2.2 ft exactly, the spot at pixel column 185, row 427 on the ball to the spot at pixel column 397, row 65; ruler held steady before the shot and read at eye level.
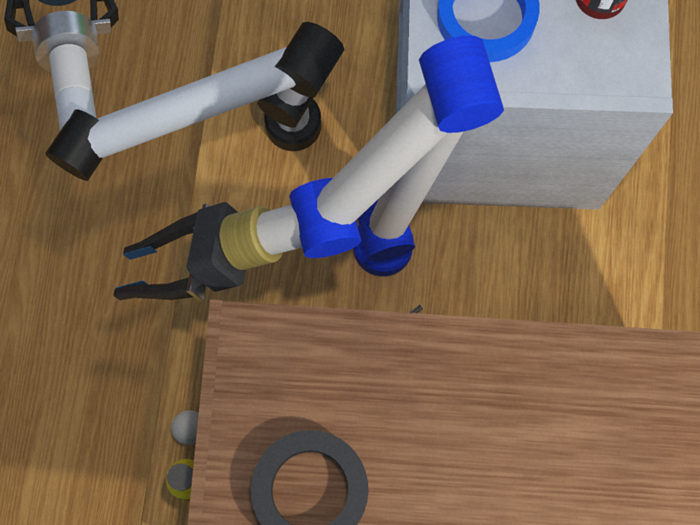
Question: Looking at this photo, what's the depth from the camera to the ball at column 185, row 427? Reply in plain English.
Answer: The depth is 5.1 ft.

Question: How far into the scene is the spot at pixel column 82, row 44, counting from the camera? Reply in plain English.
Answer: The camera is 5.2 ft from the spot at pixel column 82, row 44.

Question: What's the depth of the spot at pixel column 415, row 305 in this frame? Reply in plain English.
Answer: It's 5.5 ft away.

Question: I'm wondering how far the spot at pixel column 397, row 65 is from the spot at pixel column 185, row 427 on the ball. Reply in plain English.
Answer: It comes to 2.2 ft.

